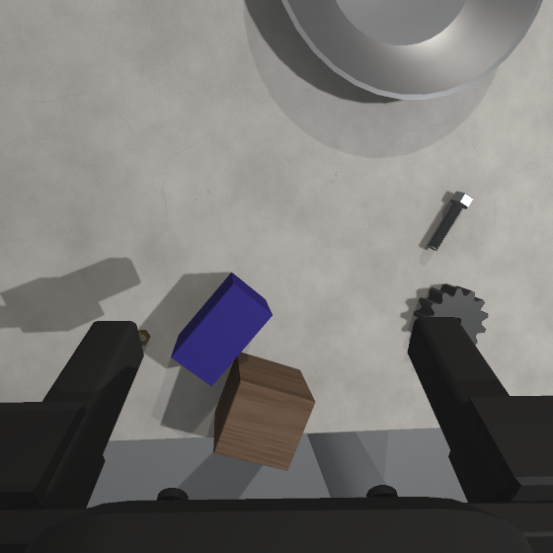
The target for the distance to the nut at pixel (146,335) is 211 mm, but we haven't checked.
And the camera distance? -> 260 mm.
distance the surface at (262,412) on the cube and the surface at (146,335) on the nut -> Roughly 94 mm in a straight line.
